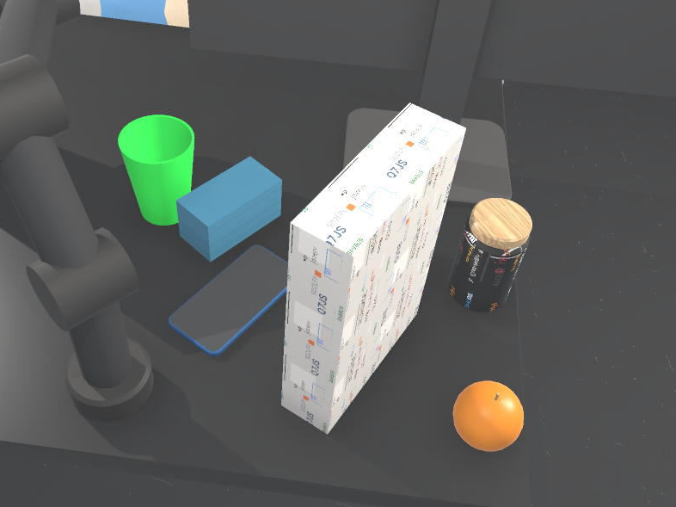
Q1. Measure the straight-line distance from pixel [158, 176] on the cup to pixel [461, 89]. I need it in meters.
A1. 0.368

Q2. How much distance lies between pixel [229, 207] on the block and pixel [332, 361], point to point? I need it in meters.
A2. 0.275

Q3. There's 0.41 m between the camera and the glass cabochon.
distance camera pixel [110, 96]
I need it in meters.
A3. 1.064

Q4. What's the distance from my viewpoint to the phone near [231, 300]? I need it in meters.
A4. 0.836

